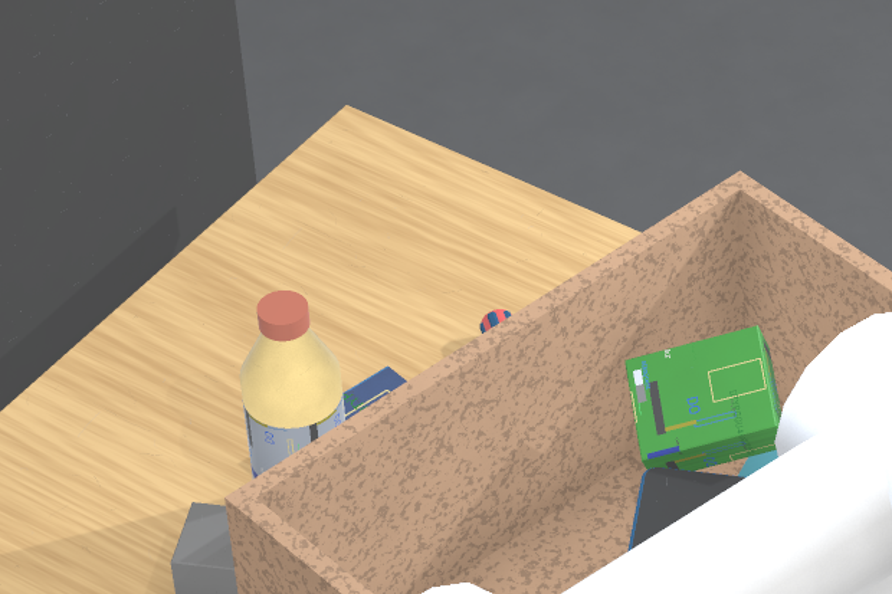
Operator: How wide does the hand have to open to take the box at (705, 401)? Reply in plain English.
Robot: Just about 0.3 feet.
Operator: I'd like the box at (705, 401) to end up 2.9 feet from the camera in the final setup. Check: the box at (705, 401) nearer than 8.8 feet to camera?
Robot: Yes.
